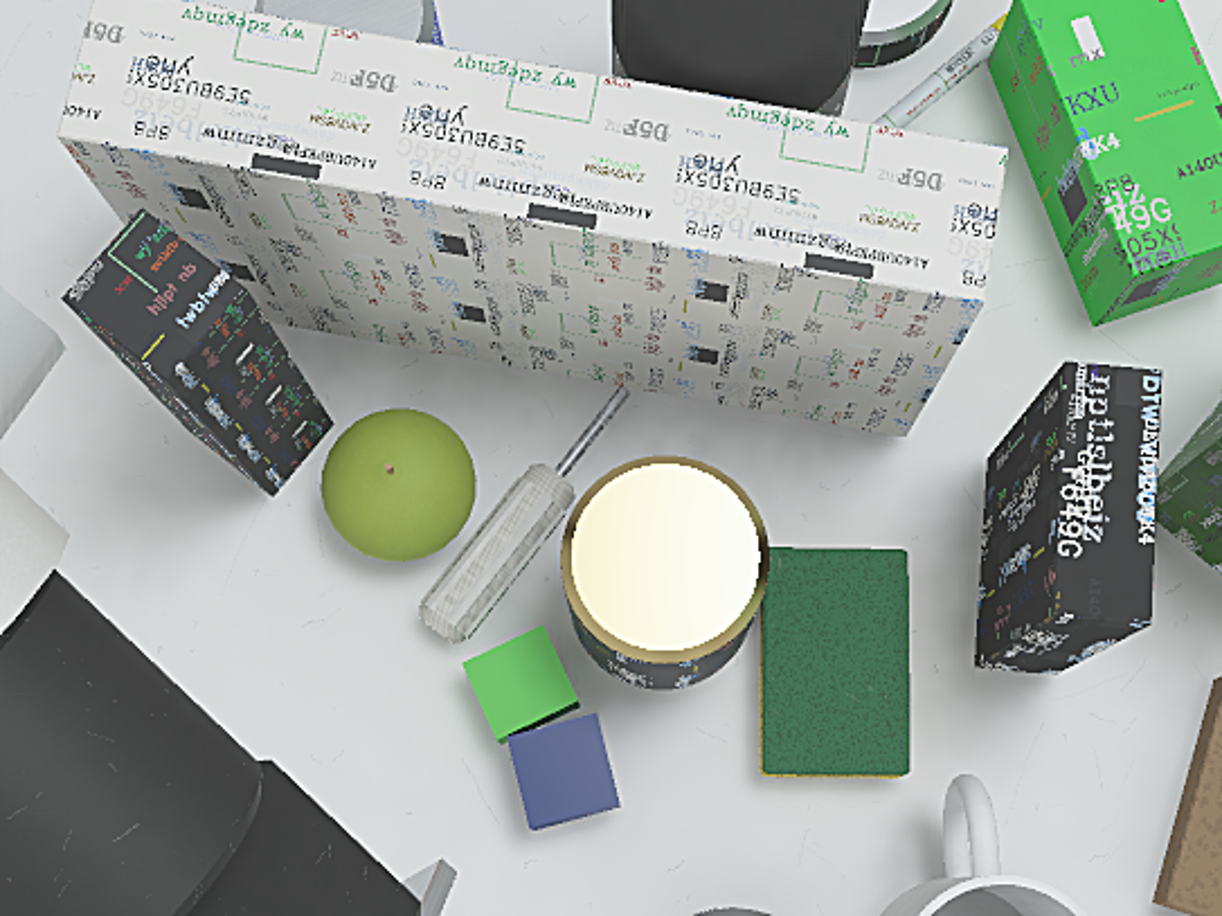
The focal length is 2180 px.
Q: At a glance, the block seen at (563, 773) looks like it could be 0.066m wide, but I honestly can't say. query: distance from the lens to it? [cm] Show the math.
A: Actual span ≈ 3.5 cm
Edge pixels: (518, 783), (608, 761)
Apparent span = √((608 − 518)² + (783 − 761)²) = 93 px
Distance = focal length × actual span ÷ apparent span = 2180 × 3.5 ÷ 93 = 82.0 cm
